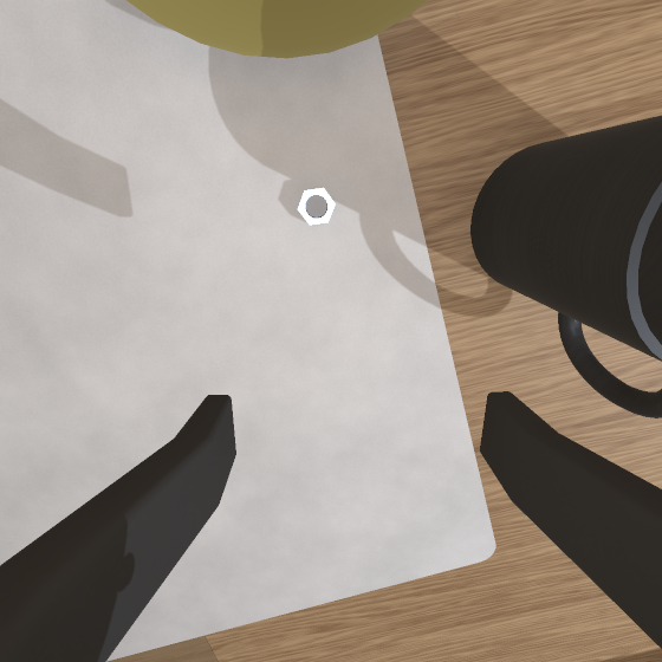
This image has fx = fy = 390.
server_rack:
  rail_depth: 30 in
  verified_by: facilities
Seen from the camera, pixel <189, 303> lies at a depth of 8.2 in.
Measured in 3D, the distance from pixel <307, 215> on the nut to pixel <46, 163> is 4.9 in.
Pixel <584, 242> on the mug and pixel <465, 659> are 13.9 in apart.
